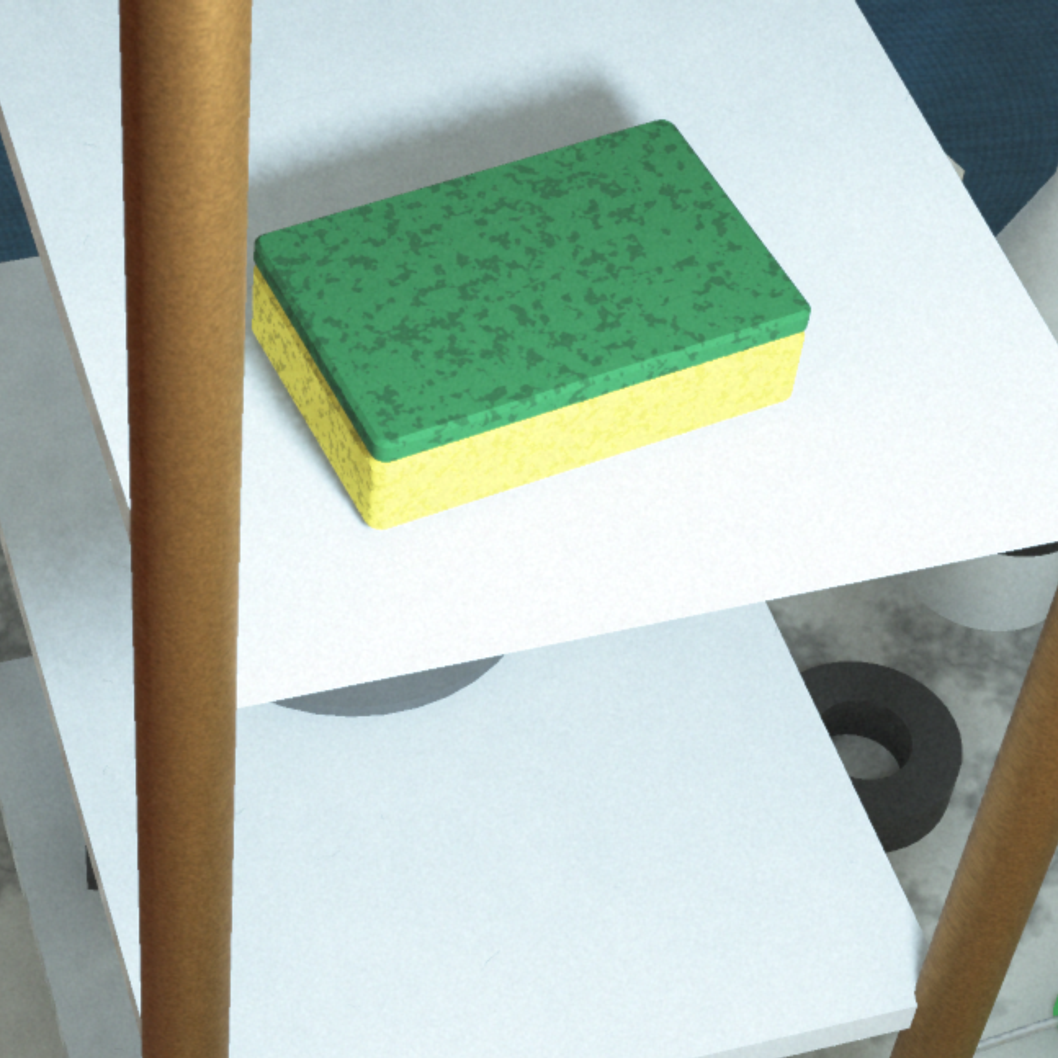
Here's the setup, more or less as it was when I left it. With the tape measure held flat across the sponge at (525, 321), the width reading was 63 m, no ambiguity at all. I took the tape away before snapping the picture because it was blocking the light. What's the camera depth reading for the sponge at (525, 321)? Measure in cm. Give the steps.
63 m can't be right, so I'll go by the picture.
True span ≈ 6.3 cm
Edges: (483, 170), (579, 467)
Apparent span = √((579 − 483)² + (467 − 170)²) = 312 px
Focal length ≈ 3040 px
Distance from the camera = focal length × true span / apparent span = 3040 × 6.3 / 312 = 61.4 cm
